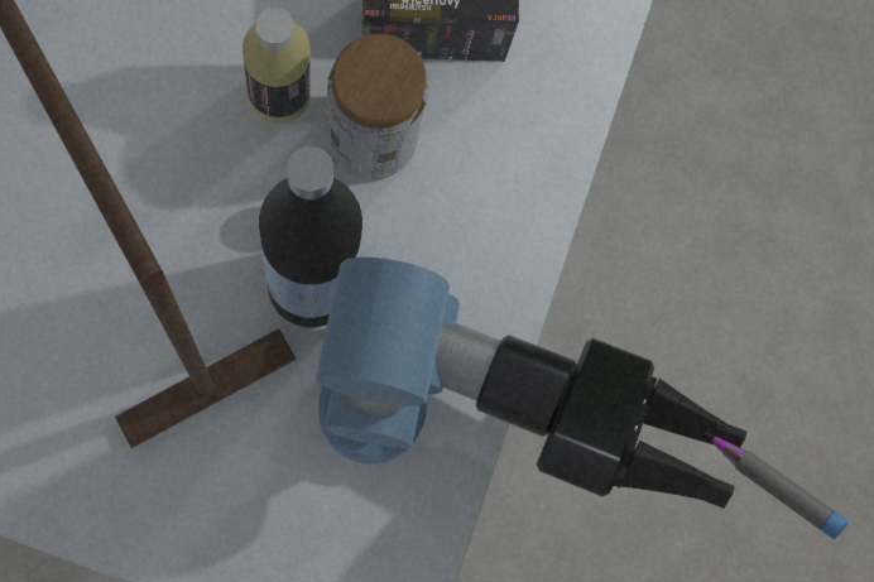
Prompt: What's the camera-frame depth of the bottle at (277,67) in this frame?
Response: 1.034 m

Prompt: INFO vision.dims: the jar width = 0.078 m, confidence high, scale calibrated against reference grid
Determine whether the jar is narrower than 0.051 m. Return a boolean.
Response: false

